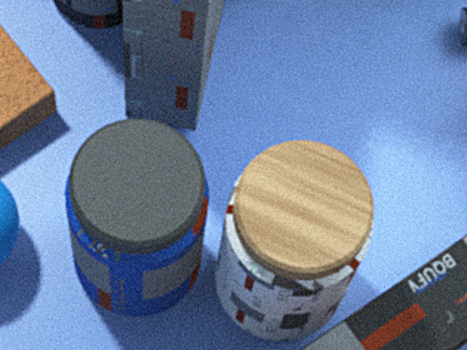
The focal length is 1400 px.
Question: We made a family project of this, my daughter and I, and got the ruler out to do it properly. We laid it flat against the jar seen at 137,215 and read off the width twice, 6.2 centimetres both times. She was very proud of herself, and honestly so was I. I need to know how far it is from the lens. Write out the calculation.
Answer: Actual size ≈ 6.2 cm (as stated)
Edges: (67, 218), (205, 218)
Size in the image = 205 − 67 = 138 px
Depth = focal length × actual size / size in the image = 1400 × 6.2 / 138 = 62.9 cm
